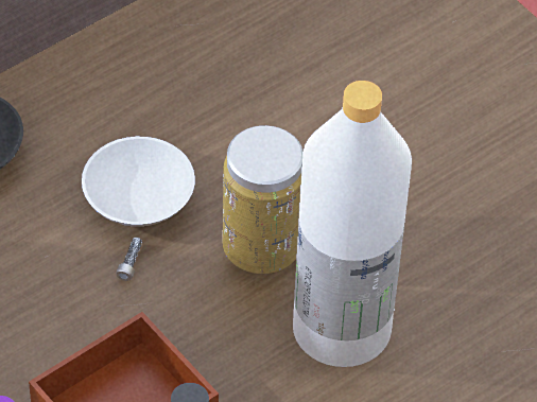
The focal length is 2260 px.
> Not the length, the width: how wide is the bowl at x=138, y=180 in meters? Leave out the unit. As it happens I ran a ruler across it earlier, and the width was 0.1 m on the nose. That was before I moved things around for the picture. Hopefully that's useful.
0.1
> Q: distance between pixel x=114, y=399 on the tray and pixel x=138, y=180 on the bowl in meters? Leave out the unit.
0.24
